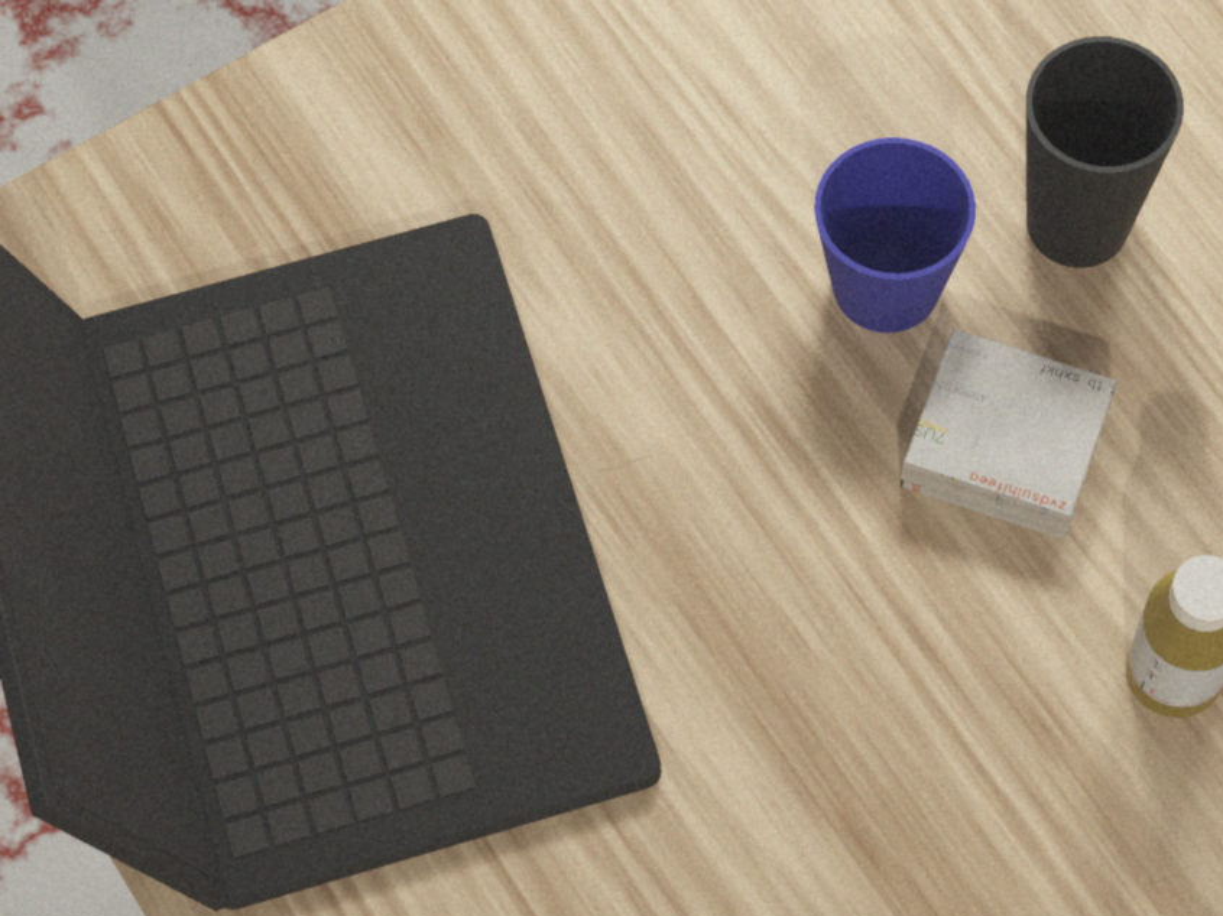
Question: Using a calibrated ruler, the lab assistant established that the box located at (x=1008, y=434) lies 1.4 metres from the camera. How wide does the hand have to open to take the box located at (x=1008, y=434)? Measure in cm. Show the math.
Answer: Depth = 140.0 cm (given)
Endpoints: (925, 405), (1090, 460)
Size in pixels = √((1090 − 925)² + (460 − 405)²) = 174 px
Focal length ≈ 3000 px
Physical size = depth × size in pixels ÷ focal length = 140.0 × 174 ÷ 3000 = 8.1 cm
